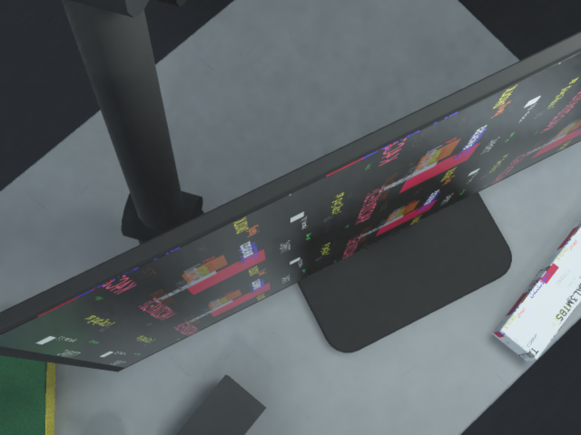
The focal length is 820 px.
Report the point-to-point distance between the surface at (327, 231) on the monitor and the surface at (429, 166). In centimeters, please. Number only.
9
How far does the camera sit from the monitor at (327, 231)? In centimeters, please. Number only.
57.7
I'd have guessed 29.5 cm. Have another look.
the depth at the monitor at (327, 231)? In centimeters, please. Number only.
57.7
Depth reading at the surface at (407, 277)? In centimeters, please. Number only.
86.7
